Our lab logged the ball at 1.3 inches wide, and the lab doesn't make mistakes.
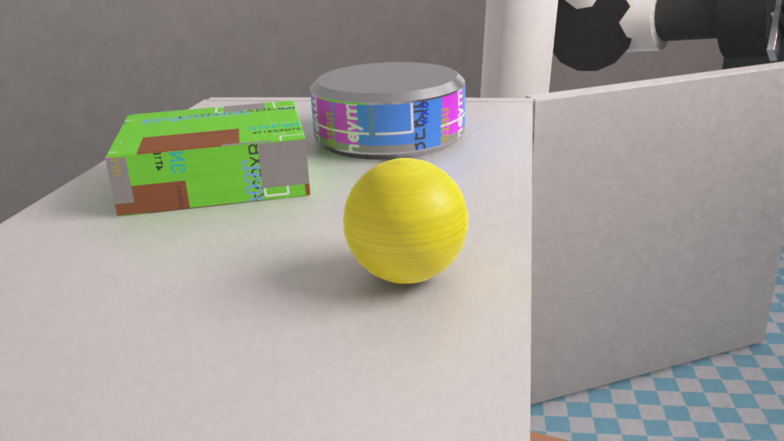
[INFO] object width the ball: 1.3 inches.
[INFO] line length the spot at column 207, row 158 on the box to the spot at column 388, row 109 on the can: 3 inches.
